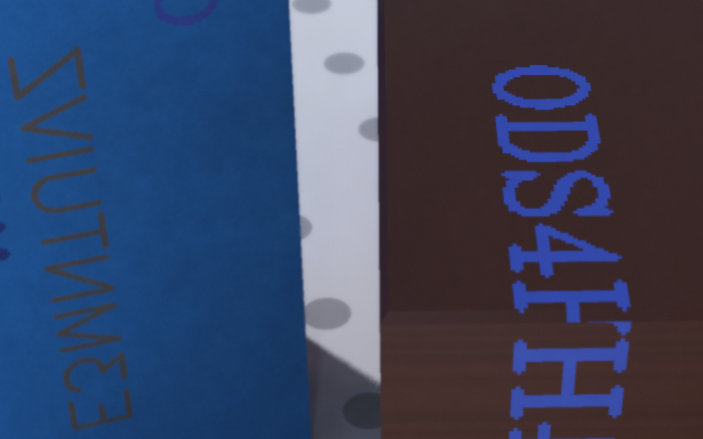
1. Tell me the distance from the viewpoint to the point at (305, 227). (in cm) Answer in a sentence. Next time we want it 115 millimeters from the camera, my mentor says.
The depth of the point at (305, 227) is 31 centimeters.
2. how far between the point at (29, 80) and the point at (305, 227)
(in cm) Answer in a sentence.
The segment joining the point at (29, 80) and the point at (305, 227) has a length of 10.4 centimeters.
